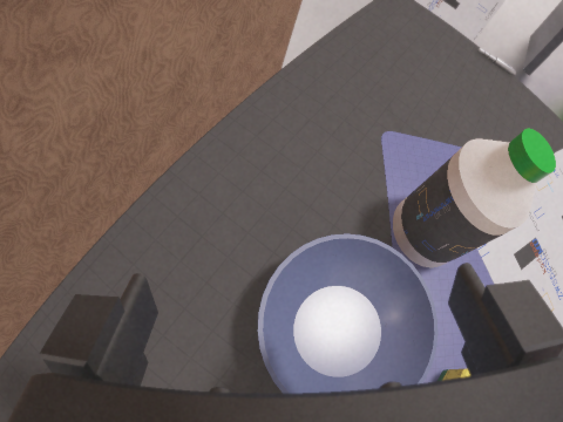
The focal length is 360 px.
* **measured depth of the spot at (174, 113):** 49.6 cm
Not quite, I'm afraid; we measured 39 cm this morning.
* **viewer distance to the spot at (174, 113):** 39 cm
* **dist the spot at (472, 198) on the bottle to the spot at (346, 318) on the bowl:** 9.2 cm
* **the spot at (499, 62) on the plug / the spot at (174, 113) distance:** 37.2 cm
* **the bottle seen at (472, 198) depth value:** 15.4 cm
